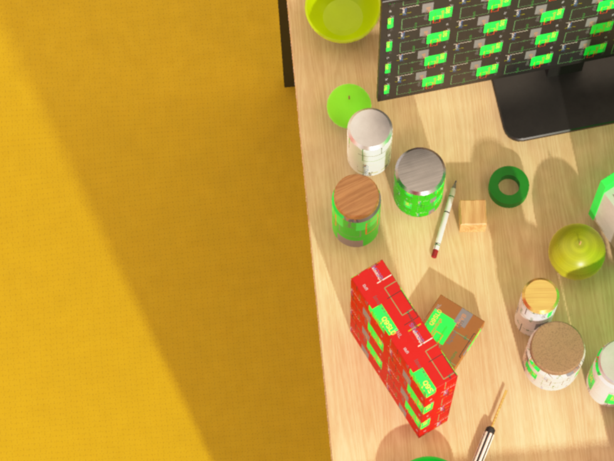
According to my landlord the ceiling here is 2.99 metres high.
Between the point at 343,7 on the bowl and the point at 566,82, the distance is 0.36 metres.
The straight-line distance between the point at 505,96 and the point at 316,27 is 0.31 metres.
